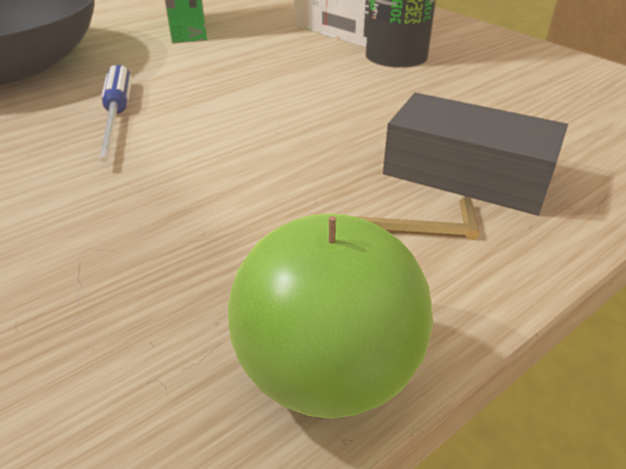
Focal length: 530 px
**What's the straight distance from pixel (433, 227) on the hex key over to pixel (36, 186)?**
About 25 centimetres, straight-line.

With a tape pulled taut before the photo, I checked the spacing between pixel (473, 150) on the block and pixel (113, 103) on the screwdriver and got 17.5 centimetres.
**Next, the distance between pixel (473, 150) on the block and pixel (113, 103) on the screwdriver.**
You said it's 17.5 centimetres.

